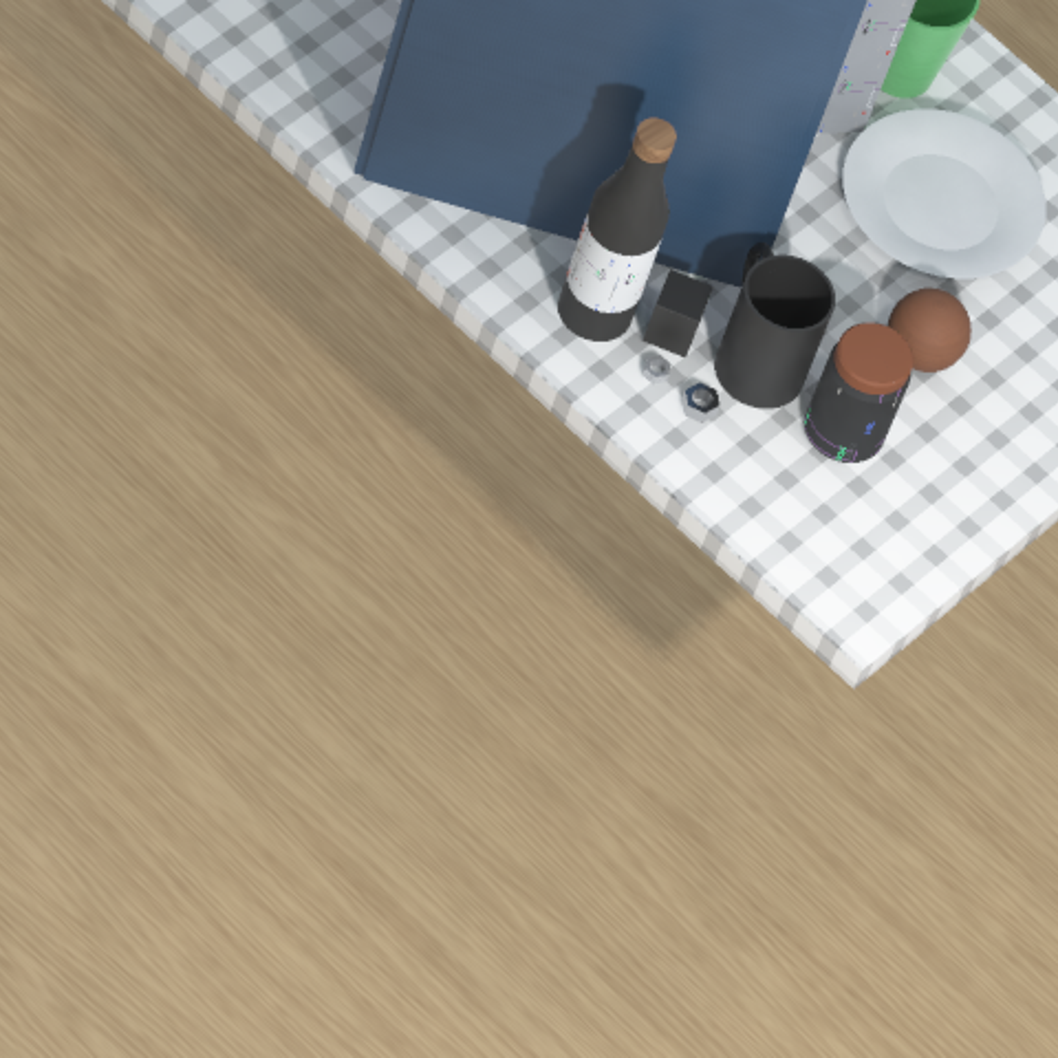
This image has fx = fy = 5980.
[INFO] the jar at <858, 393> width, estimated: 0.06 m.
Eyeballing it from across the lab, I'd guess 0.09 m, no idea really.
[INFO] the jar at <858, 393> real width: 0.06 m.
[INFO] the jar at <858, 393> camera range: 4.58 m.
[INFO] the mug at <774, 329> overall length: 0.12 m.
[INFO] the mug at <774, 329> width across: 0.07 m.
